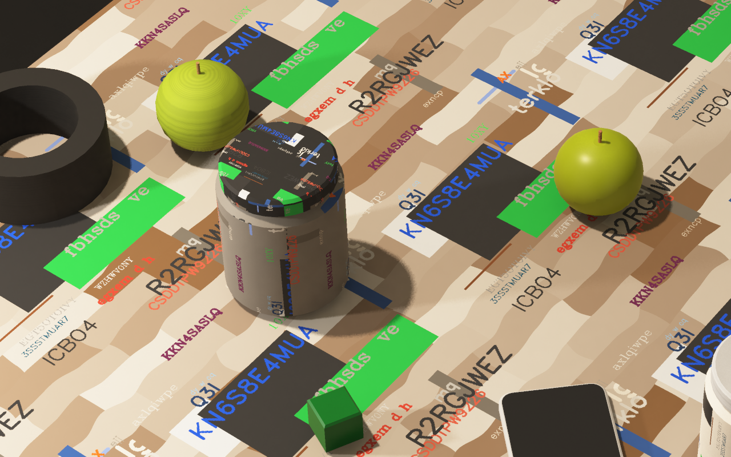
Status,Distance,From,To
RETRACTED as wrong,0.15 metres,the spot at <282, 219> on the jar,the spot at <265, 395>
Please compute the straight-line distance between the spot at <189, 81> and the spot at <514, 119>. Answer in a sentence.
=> The 3D distance between the spot at <189, 81> and the spot at <514, 119> comes to 0.24 metres.
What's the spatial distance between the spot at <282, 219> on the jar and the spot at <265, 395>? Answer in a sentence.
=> Measured point to point, the spot at <282, 219> on the jar and the spot at <265, 395> are 0.12 metres apart.
